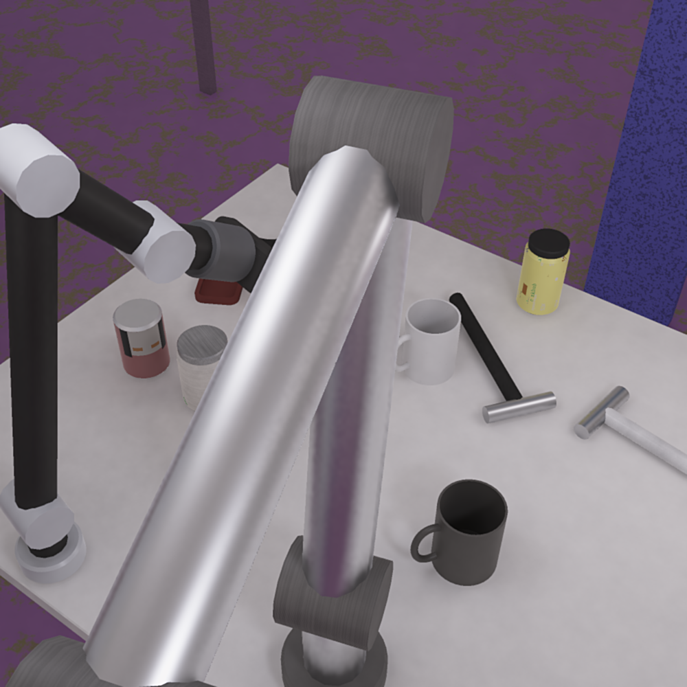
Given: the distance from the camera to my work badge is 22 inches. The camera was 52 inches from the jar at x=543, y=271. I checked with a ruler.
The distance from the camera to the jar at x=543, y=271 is 52 inches.
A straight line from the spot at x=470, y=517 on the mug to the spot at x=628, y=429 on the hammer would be 10.2 inches long.
